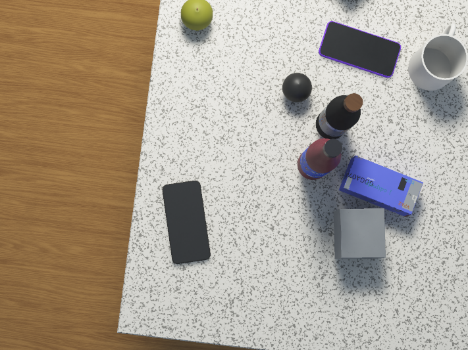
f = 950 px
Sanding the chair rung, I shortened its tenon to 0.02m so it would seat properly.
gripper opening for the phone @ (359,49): 0.07m
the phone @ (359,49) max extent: 0.15m
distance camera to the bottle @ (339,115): 1.66m
